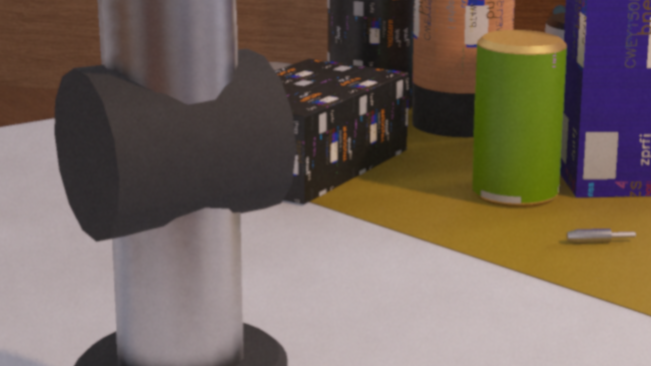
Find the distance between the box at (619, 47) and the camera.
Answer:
94.6 centimetres.
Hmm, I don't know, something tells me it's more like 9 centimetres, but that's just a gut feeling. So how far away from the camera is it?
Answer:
94.6 centimetres.
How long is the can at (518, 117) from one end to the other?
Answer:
13 centimetres.
